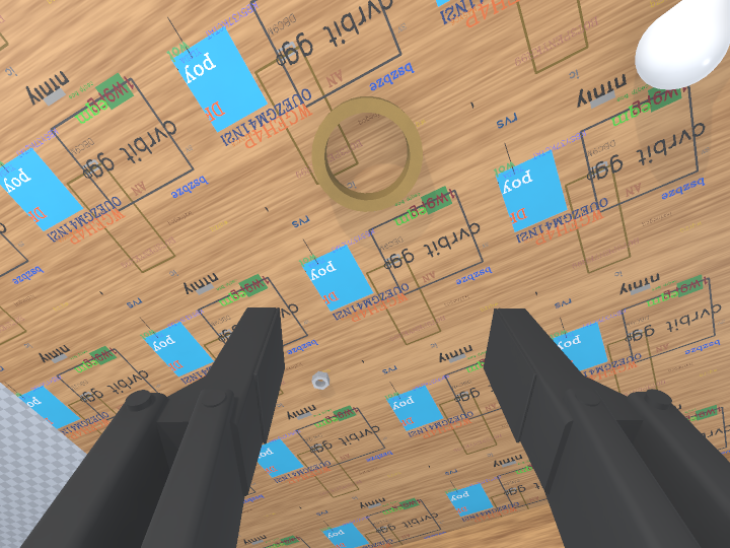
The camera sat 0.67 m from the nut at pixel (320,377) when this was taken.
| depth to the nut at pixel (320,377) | 0.67 m. |
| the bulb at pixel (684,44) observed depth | 0.395 m. |
